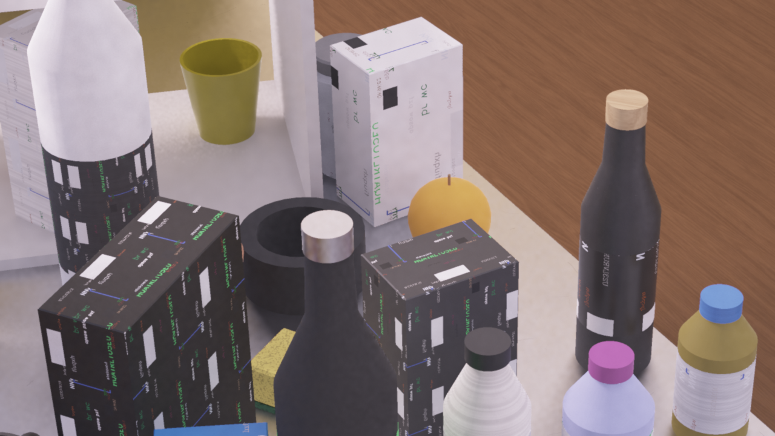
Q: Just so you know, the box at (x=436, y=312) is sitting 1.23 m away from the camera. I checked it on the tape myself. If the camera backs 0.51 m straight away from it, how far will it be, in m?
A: 1.74 m
